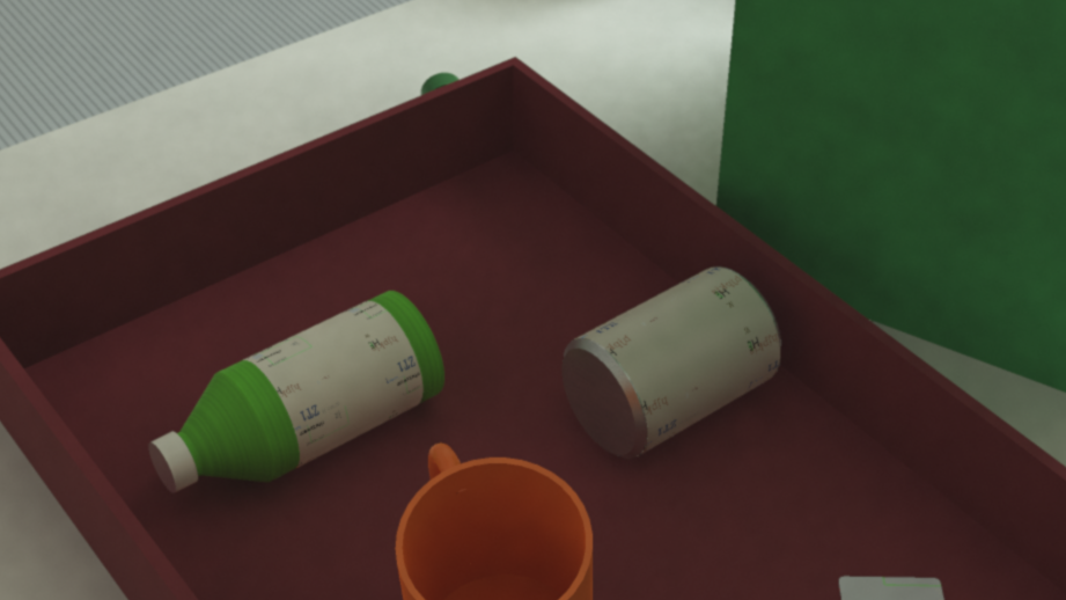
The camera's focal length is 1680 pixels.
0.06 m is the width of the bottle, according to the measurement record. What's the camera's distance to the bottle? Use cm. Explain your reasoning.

True size = 6.0 cm (as stated)
Opposite edges: (267, 348), (320, 454)
Size in the image = √((320 - 267)² + (454 - 348)²) = 119 px
Distance = focal length · true size / size in the image = 1680 · 6.0 / 119 = 84.7 cm
